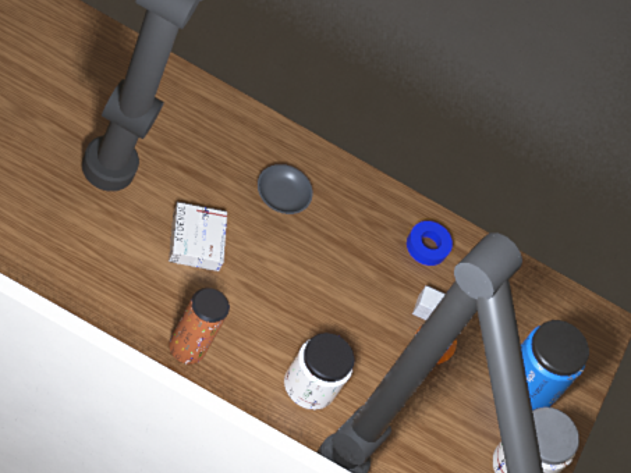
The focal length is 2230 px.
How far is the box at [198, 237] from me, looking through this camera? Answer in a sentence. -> The distance from the camera to the box at [198, 237] is 314 cm.
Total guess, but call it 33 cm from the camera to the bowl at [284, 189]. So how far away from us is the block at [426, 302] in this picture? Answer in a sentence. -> Measured from the camera, the block at [426, 302] is 320 cm away.
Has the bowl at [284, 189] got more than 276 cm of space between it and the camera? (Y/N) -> Y
